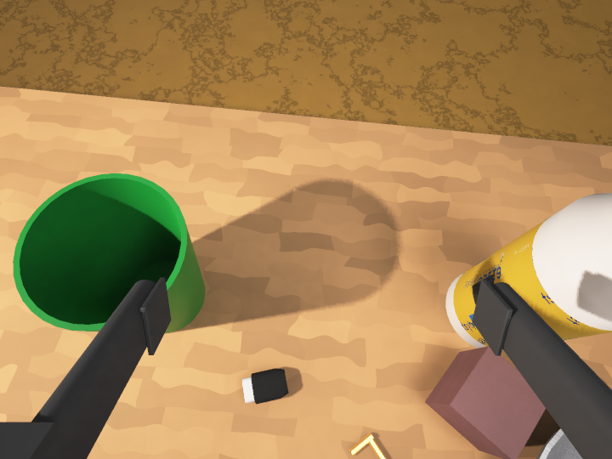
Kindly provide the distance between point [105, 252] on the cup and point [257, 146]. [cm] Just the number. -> 15.8
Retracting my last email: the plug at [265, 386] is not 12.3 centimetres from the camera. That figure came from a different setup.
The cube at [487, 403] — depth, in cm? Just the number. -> 23.1
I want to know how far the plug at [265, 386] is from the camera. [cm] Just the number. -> 26.1
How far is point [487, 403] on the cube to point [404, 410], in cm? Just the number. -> 6
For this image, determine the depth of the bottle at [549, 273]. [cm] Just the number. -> 18.1
